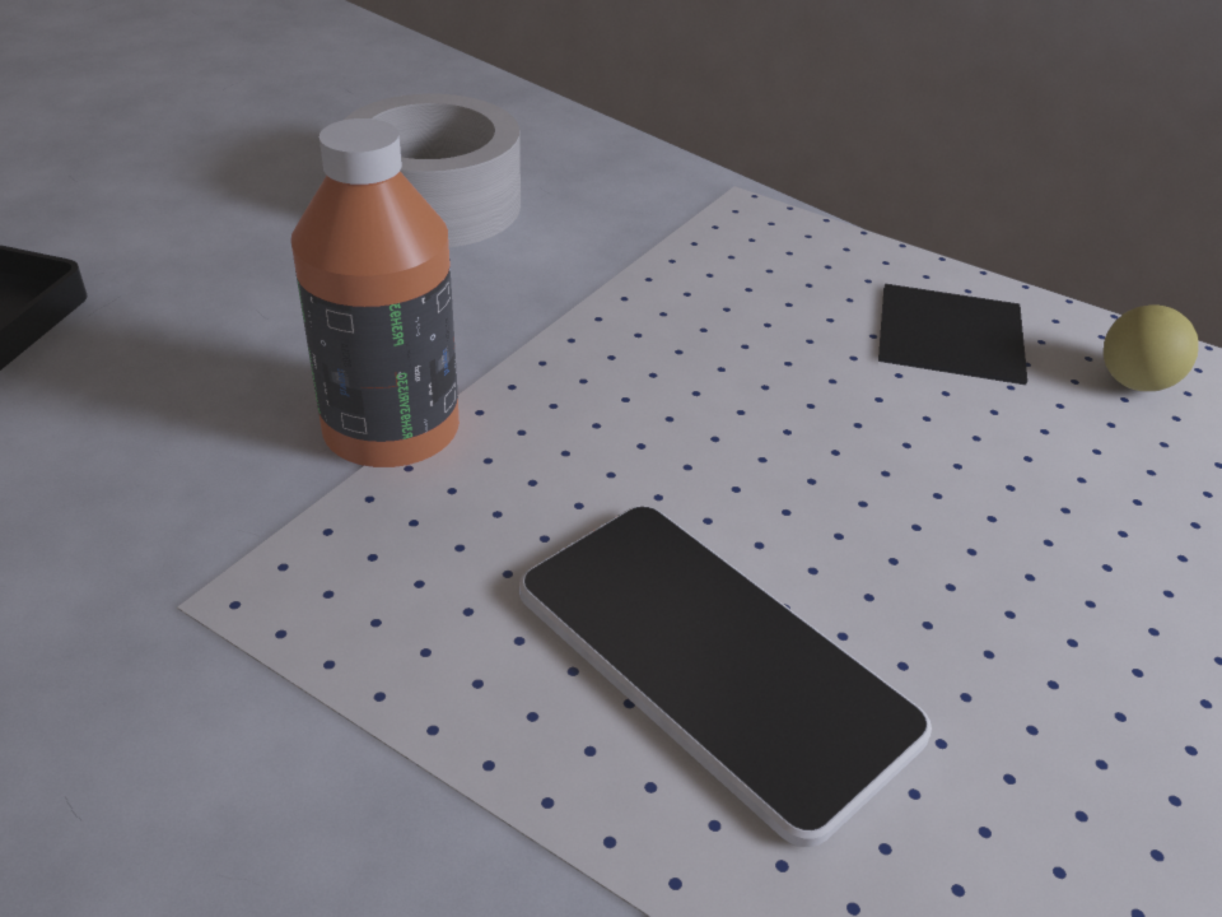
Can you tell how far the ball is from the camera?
21.2 in
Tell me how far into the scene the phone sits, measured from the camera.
16.1 in
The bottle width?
2.4 in
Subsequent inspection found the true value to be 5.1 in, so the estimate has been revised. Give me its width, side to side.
5.1 in
